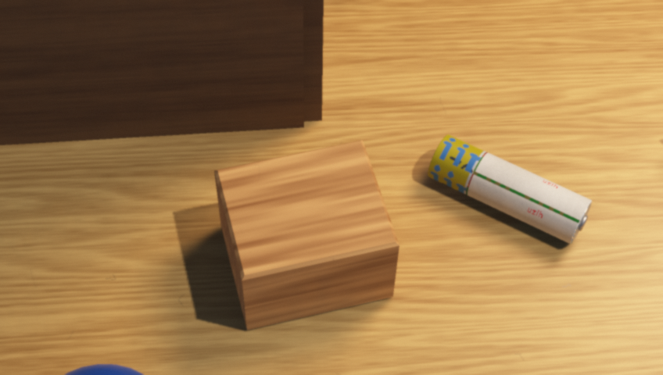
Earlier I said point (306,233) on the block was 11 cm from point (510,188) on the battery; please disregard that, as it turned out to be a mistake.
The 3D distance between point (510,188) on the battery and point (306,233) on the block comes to 9.9 cm.
